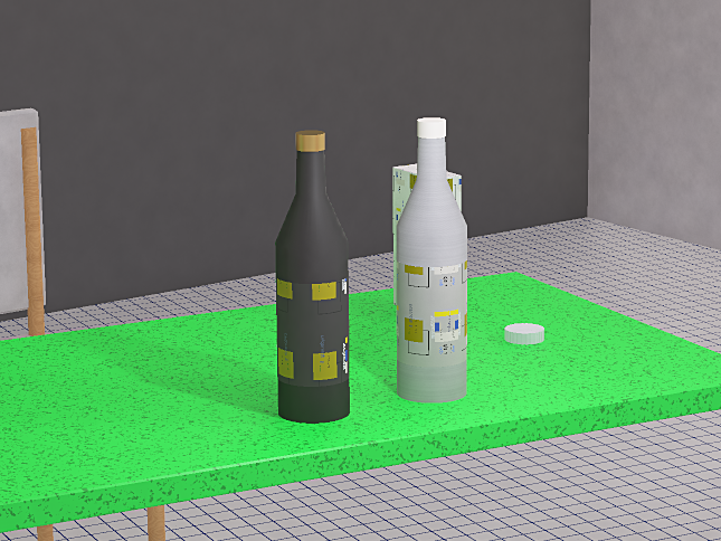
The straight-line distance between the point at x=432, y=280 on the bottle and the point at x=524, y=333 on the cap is 0.29 m.
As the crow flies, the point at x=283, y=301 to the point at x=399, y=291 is 0.15 m.
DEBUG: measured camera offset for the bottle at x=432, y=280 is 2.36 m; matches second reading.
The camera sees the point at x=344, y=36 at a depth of 6.13 m.
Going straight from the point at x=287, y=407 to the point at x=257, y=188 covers 3.74 m.
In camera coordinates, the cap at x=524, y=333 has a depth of 2.61 m.
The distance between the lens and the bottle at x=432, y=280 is 2.36 m.
